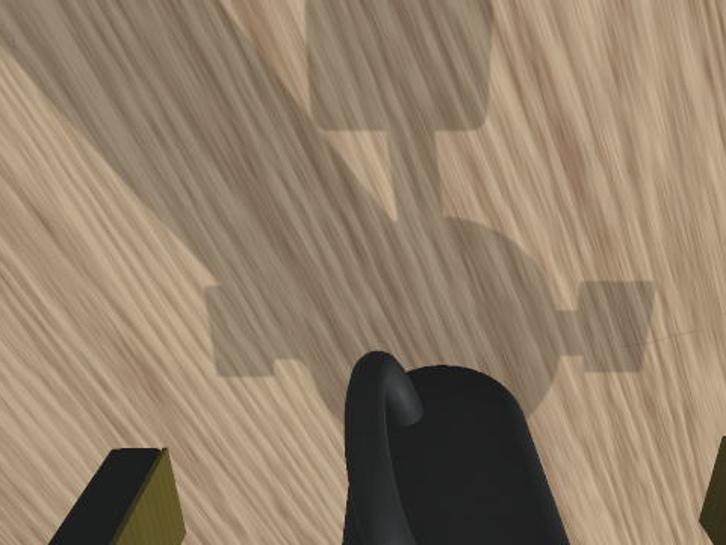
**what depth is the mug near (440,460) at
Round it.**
16 cm

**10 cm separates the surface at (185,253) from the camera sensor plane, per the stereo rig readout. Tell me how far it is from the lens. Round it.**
10 cm

